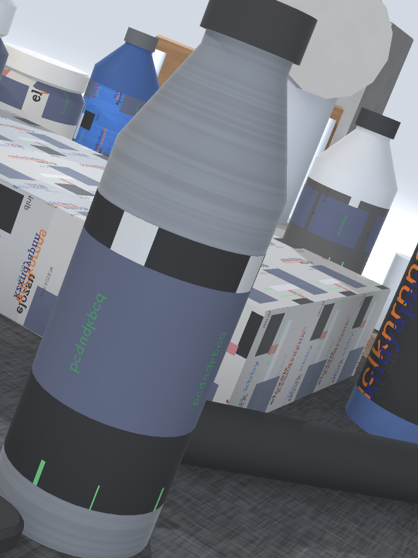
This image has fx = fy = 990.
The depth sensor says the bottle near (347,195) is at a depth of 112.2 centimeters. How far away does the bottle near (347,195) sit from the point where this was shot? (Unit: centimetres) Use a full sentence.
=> The bottle near (347,195) has a depth from the camera of 112.2 cm.
